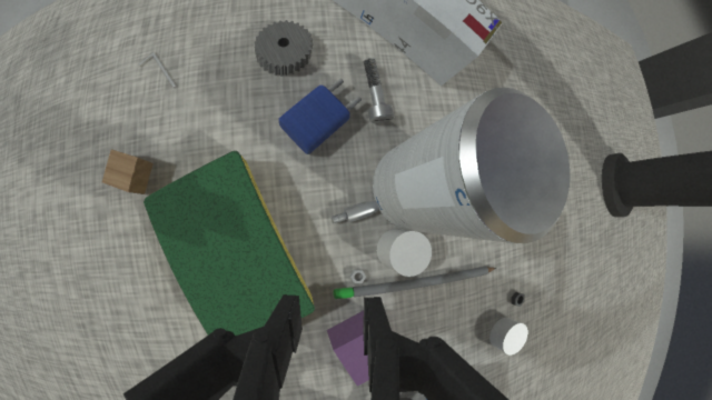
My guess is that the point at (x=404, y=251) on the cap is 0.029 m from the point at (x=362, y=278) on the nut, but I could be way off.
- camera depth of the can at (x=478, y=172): 0.093 m.
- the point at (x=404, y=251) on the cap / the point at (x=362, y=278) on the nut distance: 0.04 m.
